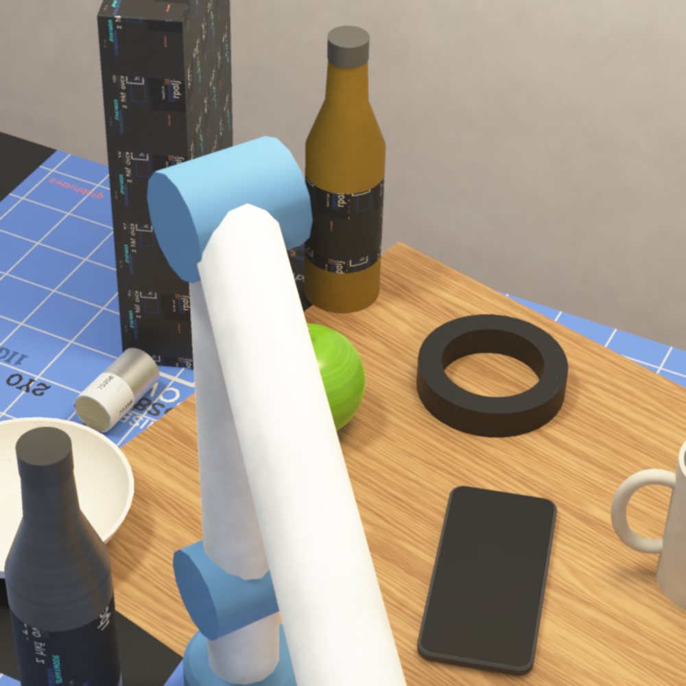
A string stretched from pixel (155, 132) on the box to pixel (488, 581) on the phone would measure 37 centimetres.
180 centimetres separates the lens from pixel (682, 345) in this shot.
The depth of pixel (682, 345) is 180 centimetres.
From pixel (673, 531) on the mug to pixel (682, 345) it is 66 centimetres.
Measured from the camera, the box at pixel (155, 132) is 122 centimetres away.
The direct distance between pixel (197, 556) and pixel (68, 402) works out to 33 centimetres.
